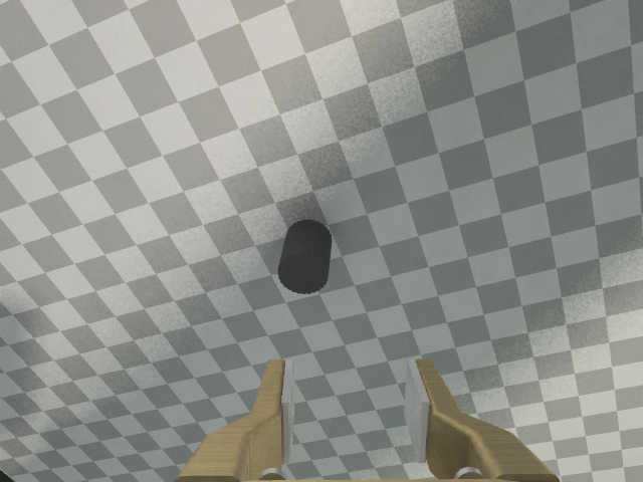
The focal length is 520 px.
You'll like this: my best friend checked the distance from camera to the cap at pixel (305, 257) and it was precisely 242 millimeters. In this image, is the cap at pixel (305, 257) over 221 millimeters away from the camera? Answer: Yep.
